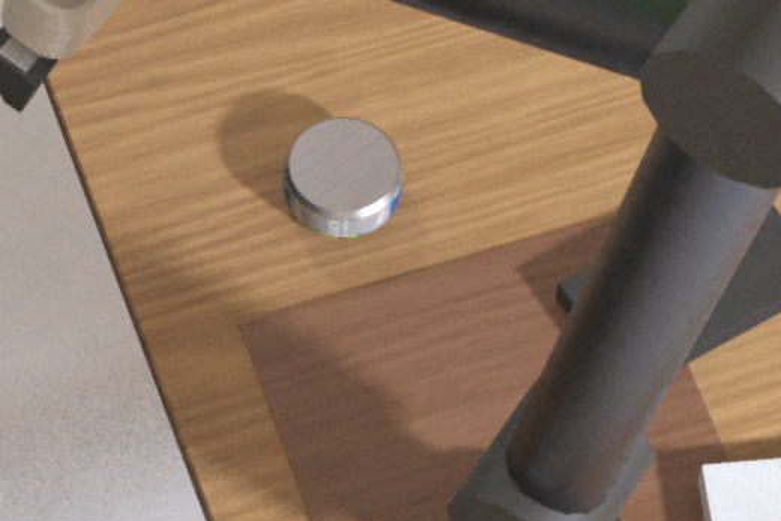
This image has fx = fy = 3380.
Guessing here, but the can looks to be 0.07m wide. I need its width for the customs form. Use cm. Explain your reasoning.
Distance from the camera ~ 240.3 cm
Opposite edges: (284, 177), (401, 177)
Apparent size = 401 - 284 = 117 px
Actual size = distance from the camera * apparent size / focal length = 240.3 * 117 / 3380 = 8.3 cm
